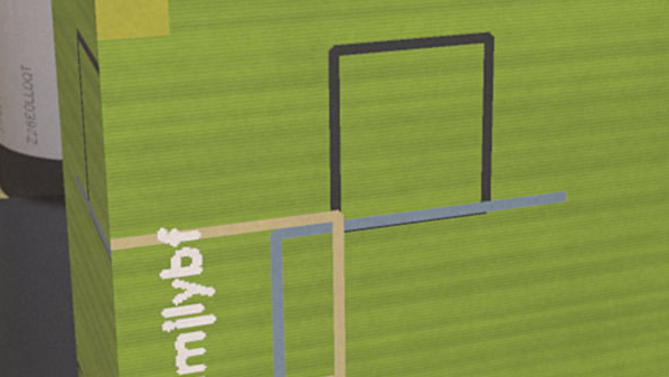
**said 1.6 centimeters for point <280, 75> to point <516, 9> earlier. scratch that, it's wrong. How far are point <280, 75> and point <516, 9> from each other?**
roughly 2.8 centimeters

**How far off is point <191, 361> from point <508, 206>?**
roughly 4 centimeters

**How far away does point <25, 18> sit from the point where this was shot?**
roughly 40.4 centimeters

